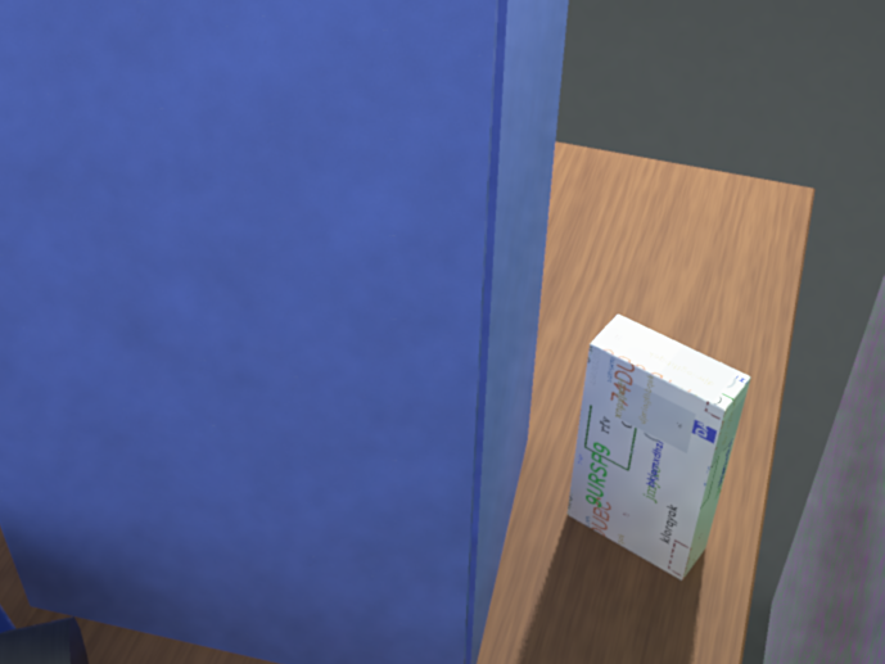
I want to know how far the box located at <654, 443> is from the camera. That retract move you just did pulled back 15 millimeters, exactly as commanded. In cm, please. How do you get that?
True size ≈ 10.0 cm
Edge pixels: (578, 428), (726, 467)
Apparent size = sqrt((726 - 578)^2 + (467 - 428)^2) = 153 px
Focal length ≈ 1230 px
Depth = focal length * true size / apparent size = 1230 * 10.0 / 153 = 80.4 cm
